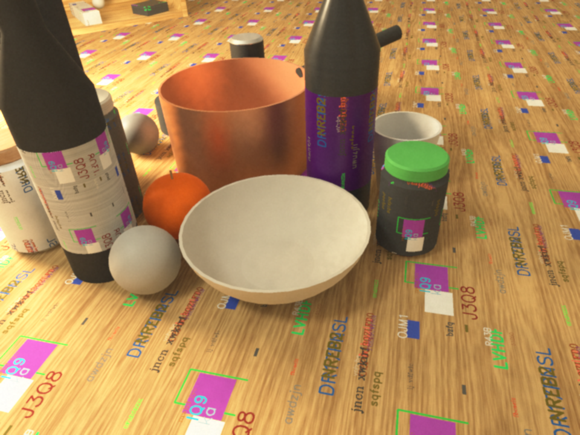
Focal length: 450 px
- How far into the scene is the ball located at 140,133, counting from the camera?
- 25.4 inches.
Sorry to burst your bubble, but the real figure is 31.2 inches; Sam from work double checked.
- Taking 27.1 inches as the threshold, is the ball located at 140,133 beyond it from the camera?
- Yep.
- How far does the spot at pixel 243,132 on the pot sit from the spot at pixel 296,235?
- 6.7 inches.
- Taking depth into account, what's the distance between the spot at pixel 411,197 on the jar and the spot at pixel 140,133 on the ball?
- 19.8 inches.
